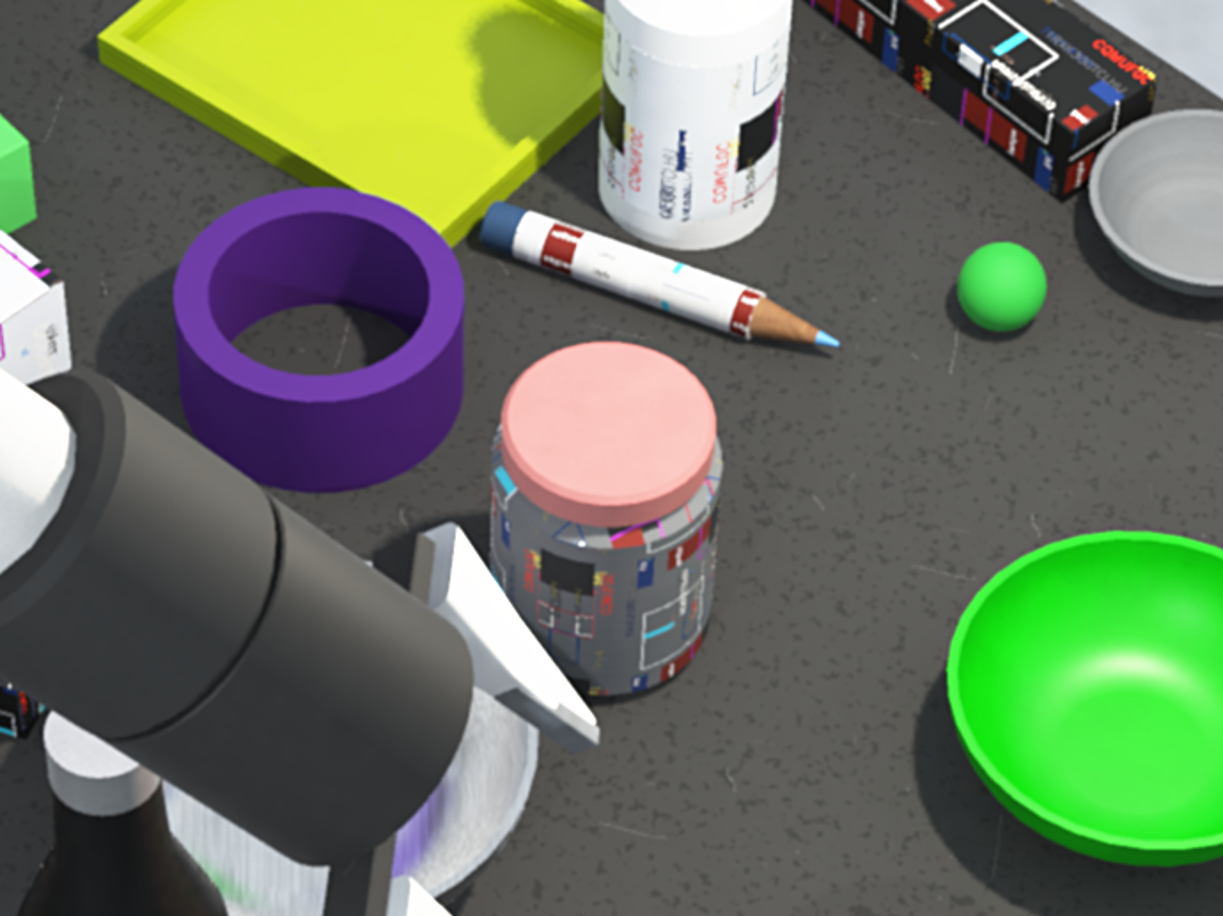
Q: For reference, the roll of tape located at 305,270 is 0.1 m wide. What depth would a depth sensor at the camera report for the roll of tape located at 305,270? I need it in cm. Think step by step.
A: Physical size = 10.0 cm (from the question)
Opposite edges: (178, 341), (463, 341)
Size in pixels = 463 − 178 = 285 px
Focal length ≈ 4410 px
Depth = focal length × physical size / size in pixels = 4410 × 10.0 / 285 = 154.7 cm
